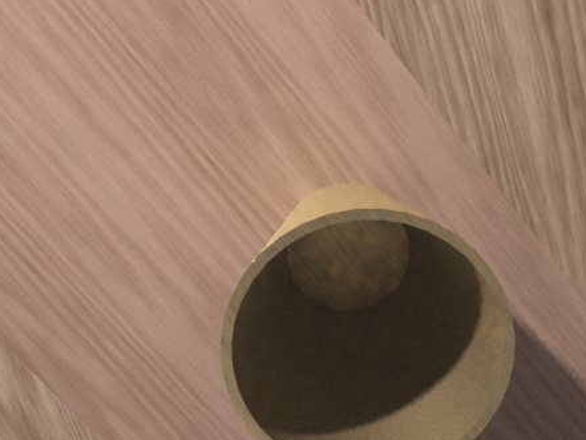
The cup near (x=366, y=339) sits 27.4 cm from the camera.
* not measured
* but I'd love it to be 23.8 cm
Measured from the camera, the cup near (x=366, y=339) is 27.4 cm away.
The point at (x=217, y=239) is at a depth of 29.7 cm.
